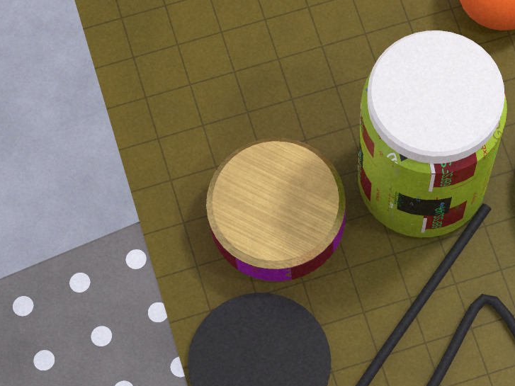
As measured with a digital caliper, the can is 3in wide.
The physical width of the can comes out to 3in.
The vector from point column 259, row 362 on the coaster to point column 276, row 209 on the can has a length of 3in.
